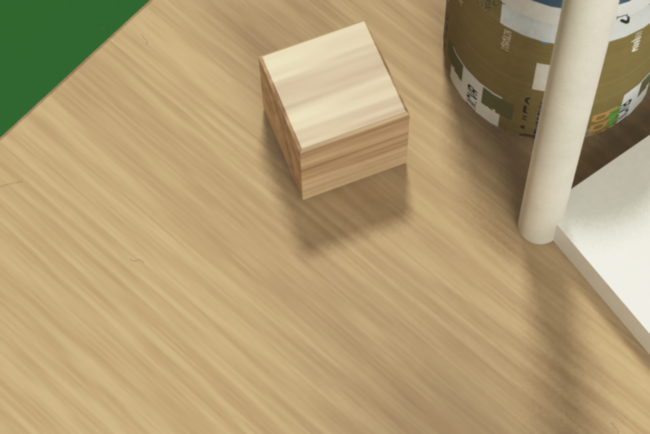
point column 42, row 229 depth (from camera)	690 mm
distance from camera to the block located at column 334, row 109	661 mm
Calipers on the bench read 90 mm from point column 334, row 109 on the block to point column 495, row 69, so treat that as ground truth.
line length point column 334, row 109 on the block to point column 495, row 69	90 mm
